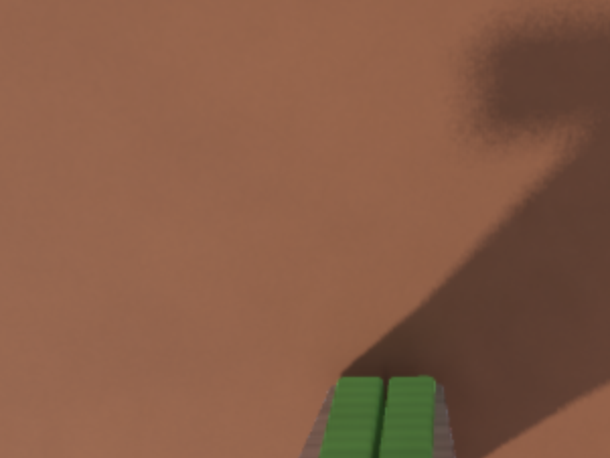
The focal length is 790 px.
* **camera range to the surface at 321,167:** 10 cm
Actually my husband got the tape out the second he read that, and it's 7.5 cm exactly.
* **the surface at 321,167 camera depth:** 7.5 cm
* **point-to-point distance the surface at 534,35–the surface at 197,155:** 3.3 cm
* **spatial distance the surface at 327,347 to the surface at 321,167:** 2 cm
